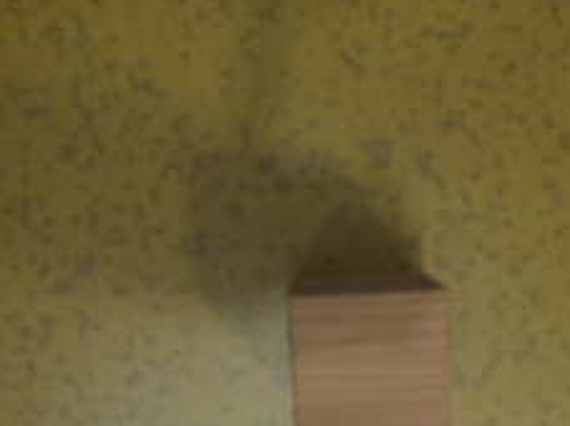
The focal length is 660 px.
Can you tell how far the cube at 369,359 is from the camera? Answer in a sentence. It's 176 mm away.
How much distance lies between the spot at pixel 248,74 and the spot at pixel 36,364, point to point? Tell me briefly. Looks like 126 mm.
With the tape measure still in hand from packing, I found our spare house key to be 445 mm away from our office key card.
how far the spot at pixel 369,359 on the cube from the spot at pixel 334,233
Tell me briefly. 55 mm or so.
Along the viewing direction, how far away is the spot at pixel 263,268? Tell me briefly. Close to 221 mm.
